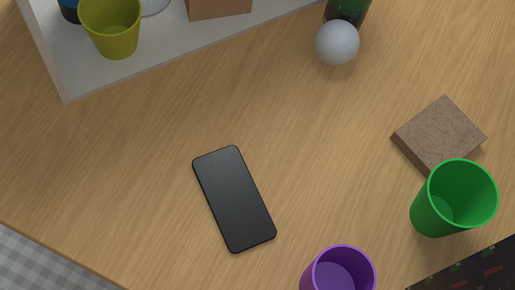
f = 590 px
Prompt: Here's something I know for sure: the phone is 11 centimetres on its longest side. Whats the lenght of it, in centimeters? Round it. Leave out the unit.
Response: 11

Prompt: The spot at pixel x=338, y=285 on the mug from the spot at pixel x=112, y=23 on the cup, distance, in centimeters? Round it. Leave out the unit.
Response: 38

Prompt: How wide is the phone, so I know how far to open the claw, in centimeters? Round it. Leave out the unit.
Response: 5

